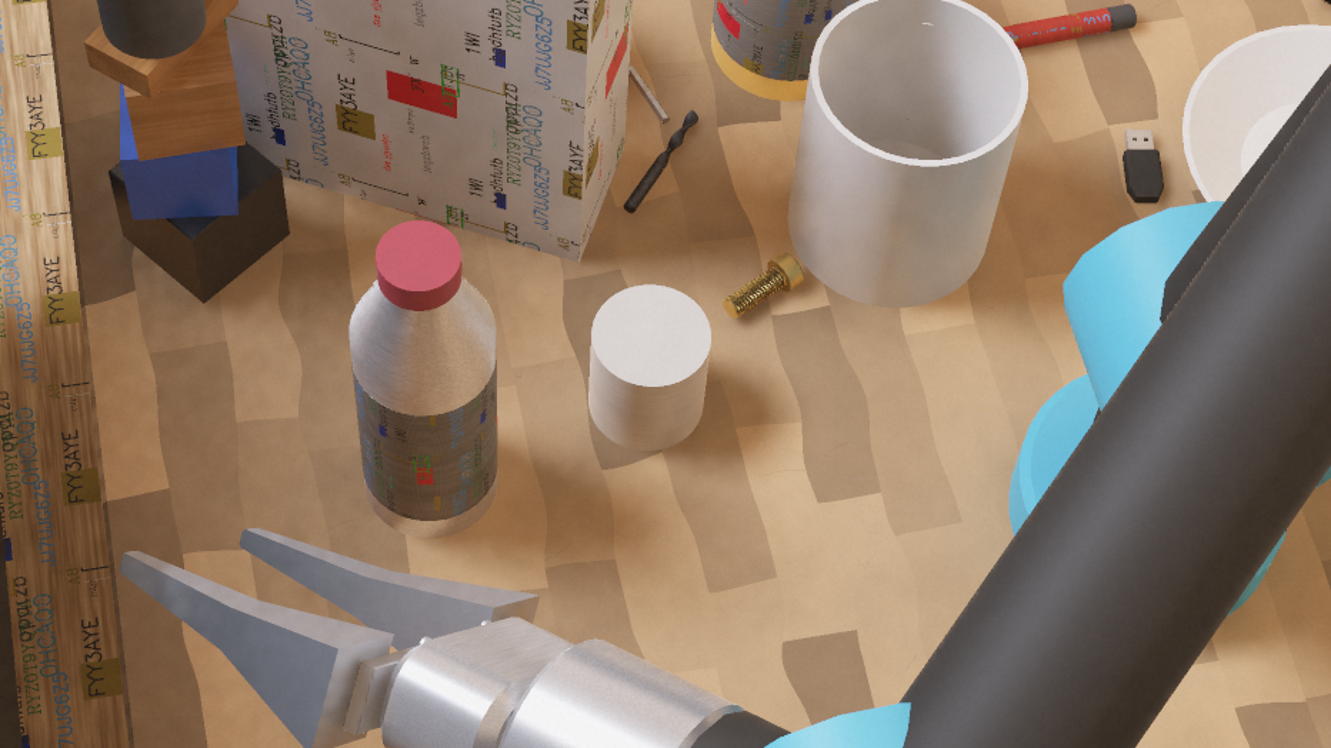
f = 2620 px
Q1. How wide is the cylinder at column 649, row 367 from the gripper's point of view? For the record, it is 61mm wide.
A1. 61mm

